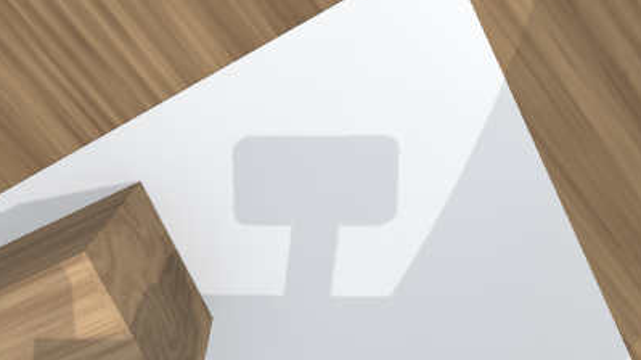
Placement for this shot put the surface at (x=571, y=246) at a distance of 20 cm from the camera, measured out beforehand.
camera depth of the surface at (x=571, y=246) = 20 cm
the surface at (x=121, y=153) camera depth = 18.6 cm
